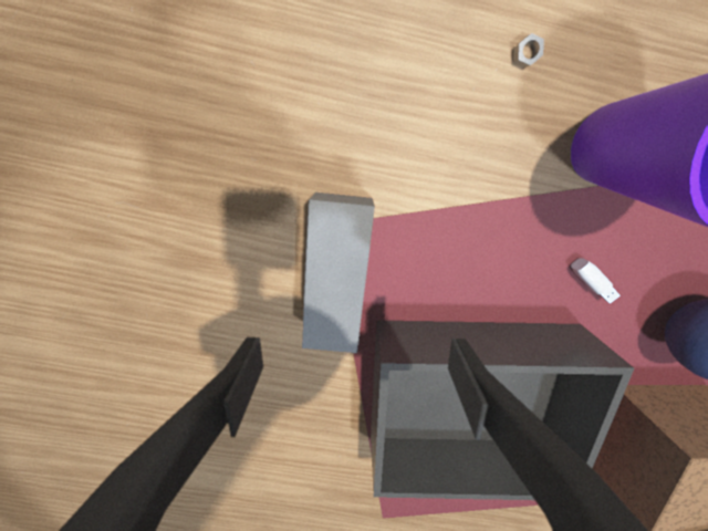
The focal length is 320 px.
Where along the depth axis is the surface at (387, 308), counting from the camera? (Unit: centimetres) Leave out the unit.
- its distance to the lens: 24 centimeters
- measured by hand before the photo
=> 24
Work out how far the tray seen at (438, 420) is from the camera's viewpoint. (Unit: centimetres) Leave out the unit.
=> 27.8
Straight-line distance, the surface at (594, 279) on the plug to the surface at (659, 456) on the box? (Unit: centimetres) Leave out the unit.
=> 13.7
